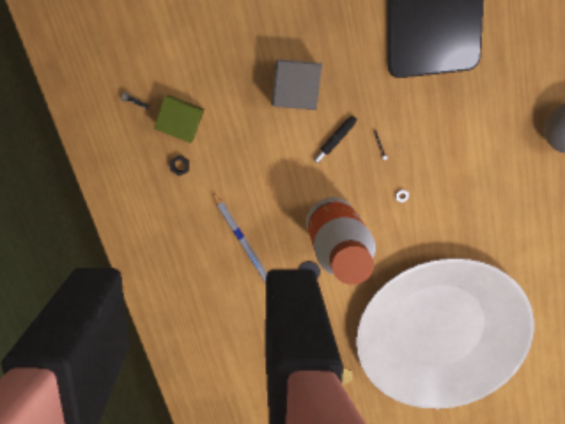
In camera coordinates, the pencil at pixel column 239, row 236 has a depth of 40.8 centimeters.
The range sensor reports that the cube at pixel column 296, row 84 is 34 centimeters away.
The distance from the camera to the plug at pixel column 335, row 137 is 38 centimeters.
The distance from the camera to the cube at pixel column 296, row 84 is 34 centimeters.
